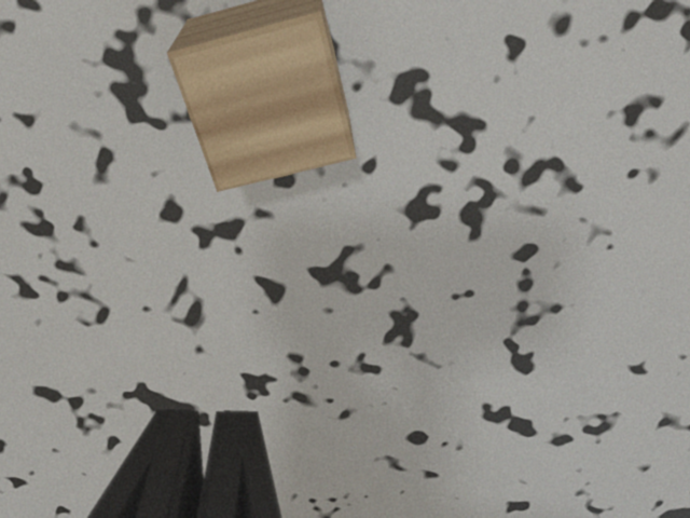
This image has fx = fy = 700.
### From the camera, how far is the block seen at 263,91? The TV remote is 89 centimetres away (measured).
12.5 centimetres

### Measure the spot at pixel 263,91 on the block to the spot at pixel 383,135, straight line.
4.2 centimetres

